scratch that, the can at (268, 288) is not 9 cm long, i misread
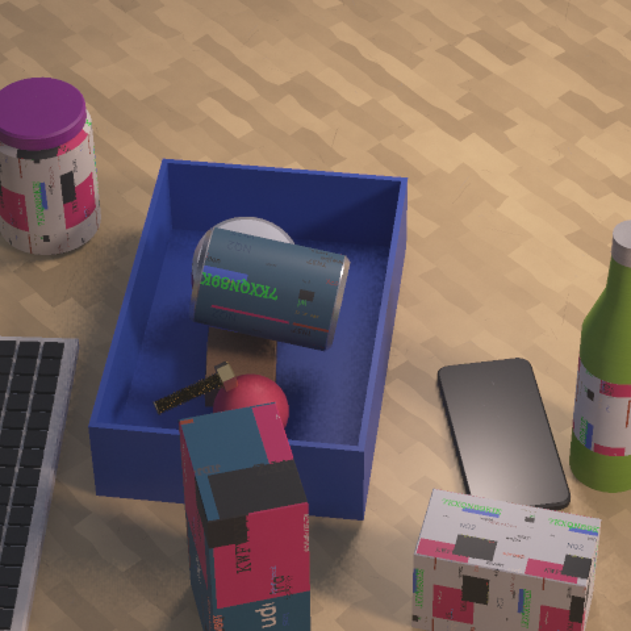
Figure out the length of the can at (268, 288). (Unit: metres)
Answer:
around 0.11m
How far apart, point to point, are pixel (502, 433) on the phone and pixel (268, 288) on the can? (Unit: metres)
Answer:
around 0.21m
